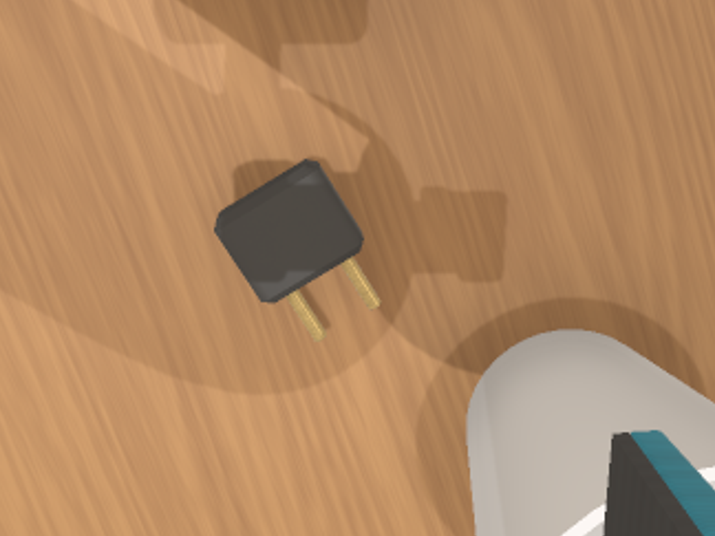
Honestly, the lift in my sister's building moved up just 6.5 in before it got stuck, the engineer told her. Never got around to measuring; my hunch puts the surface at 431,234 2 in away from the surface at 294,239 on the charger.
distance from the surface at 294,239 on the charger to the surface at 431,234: 1.7 in
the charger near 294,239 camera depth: 9.7 in
